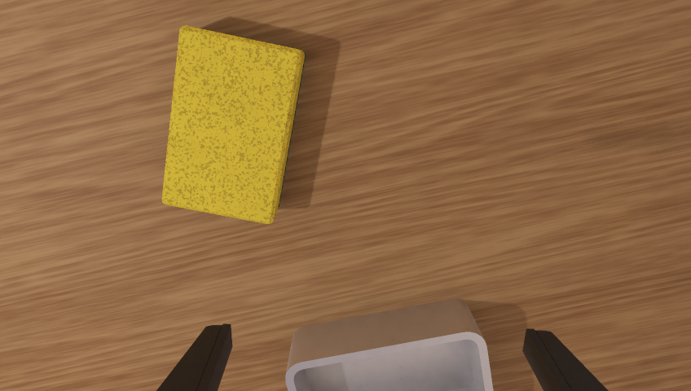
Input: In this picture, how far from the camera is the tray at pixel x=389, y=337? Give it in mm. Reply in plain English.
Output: Approximately 290 mm.
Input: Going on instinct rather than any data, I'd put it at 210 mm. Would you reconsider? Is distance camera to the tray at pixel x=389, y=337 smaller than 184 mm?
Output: no
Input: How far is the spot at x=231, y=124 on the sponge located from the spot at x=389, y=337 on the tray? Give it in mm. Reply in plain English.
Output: I get 153 mm.
